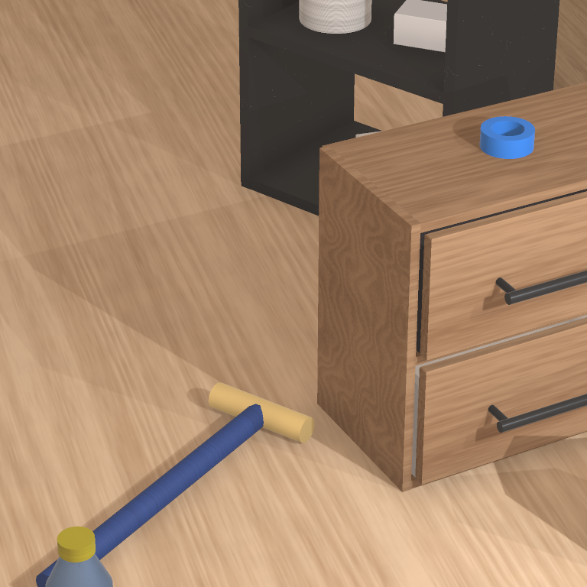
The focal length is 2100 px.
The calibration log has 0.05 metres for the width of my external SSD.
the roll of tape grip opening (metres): 0.05
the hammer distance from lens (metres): 2
